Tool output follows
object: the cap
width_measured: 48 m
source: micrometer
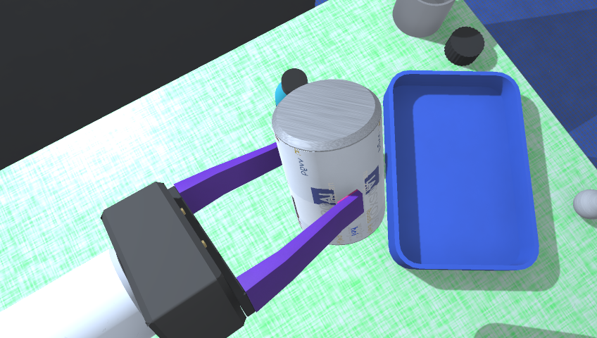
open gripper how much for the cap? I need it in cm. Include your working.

48 m can't be right, so I'll go by the picture.
Depth ~ 61.7 cm
Endpoints: (449, 37), (478, 55)
Size in the image = sqrt((478 - 449)**2 + (55 - 37)**2) = 34 px
Focal length ~ 430 px
Physical size = depth * size in the image / focal length = 61.7 * 34 / 430 = 4.9 cm
